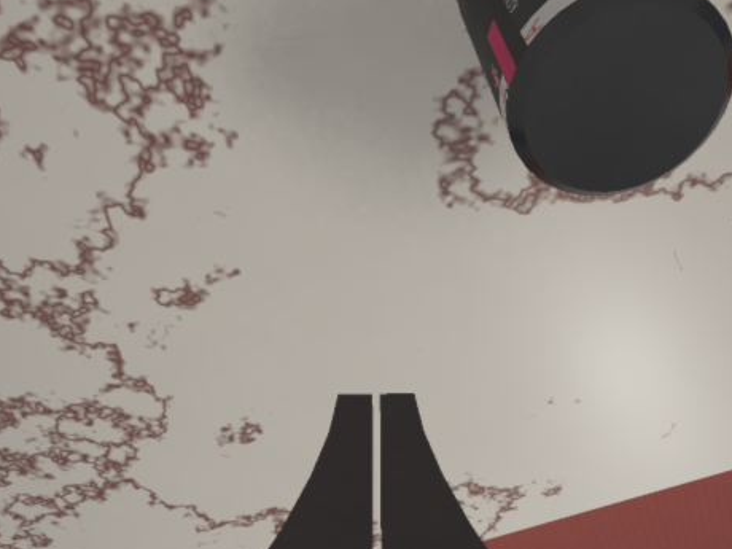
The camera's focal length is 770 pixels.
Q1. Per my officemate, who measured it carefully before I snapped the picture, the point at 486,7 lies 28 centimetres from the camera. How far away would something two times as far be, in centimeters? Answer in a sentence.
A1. That comes to 56 cm.

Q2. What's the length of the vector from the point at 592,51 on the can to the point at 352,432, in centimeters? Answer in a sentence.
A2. The direct distance between the point at 592,51 on the can and the point at 352,432 works out to 17.1 cm.

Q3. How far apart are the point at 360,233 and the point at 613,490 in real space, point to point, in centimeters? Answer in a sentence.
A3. The point at 360,233 and the point at 613,490 are 33.2 cm apart.

